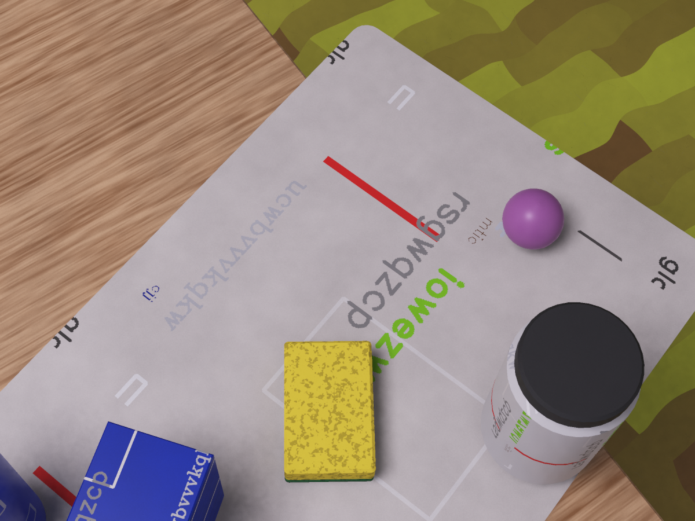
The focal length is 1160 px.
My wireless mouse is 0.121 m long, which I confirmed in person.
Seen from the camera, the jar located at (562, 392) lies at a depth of 0.636 m.
